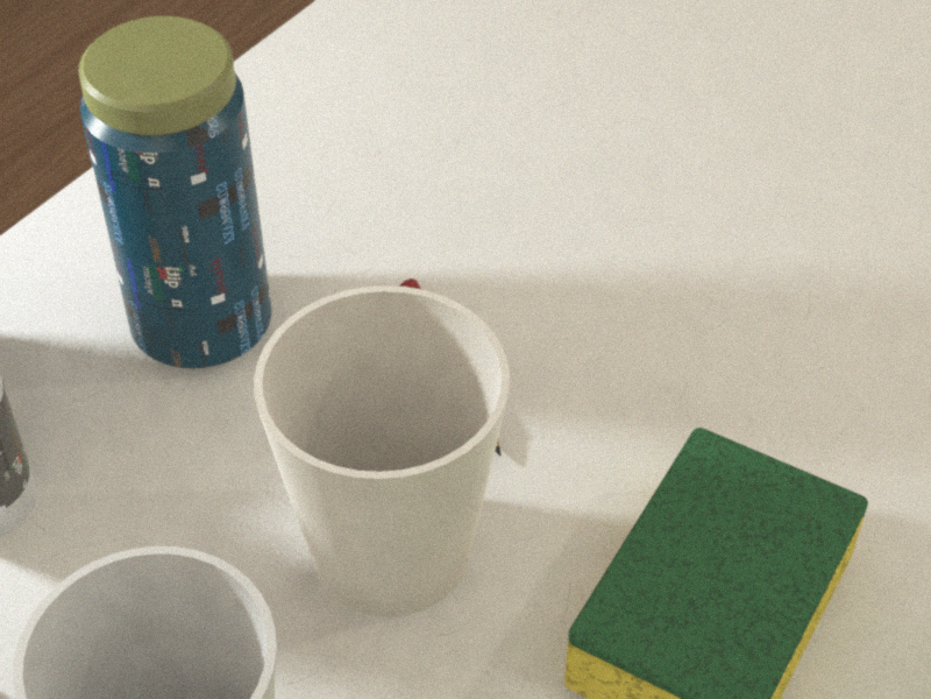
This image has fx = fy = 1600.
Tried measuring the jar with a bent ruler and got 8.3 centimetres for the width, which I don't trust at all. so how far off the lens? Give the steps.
True span ≈ 6.3 cm
Endpoints: (103, 208), (254, 175)
Span in pixels = √((254 − 103)² + (208 − 175)²) = 155 px
Distance = focal length × true span / span in pixels = 1600 × 6.3 / 155 = 65.0 cm
